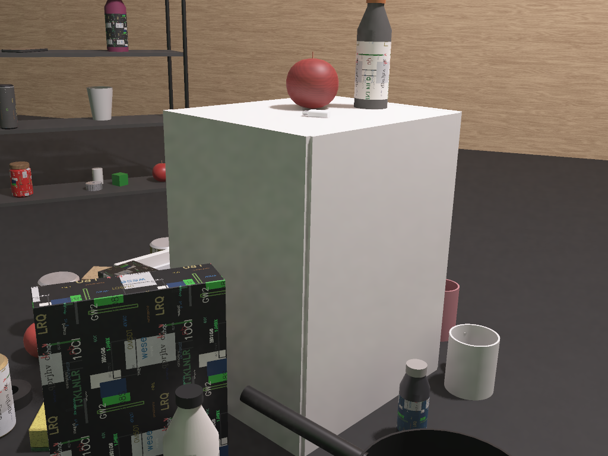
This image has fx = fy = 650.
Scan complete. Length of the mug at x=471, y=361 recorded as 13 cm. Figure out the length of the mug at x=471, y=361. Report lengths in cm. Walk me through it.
Actual size: about 13.0 cm (given)
So the length is 13.0 cm.
